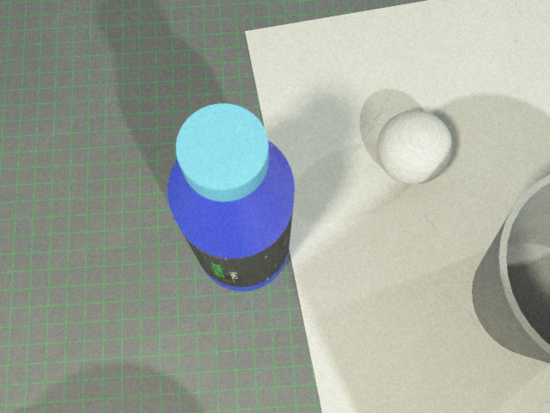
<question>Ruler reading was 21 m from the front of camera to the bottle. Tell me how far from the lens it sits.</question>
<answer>I think there's been a mix-up: it looks like 21.2 cm, not 21 m.</answer>
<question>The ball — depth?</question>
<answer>32.5 cm</answer>
